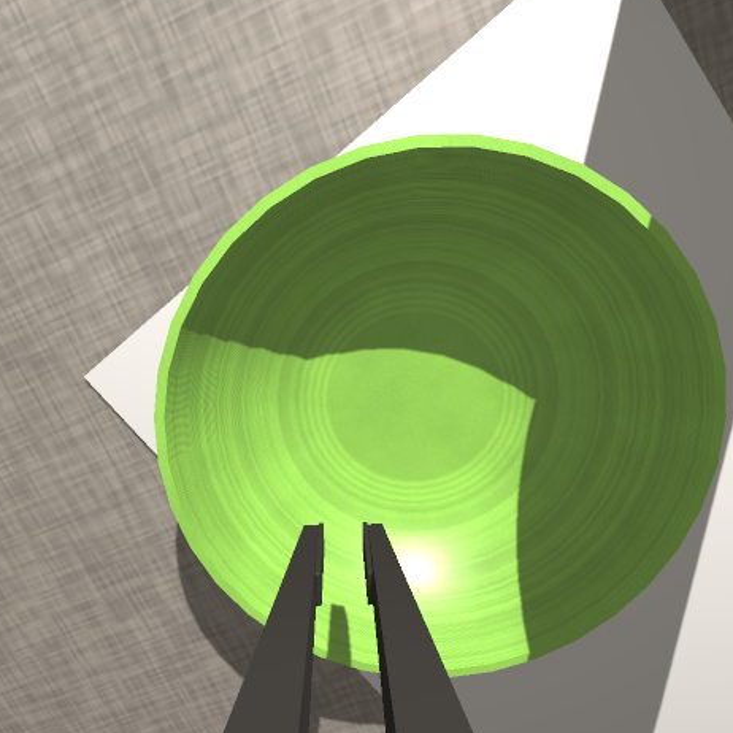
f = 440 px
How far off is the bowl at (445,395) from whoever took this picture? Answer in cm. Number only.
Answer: 17.3
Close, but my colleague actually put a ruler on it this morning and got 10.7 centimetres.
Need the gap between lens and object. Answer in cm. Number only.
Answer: 10.7
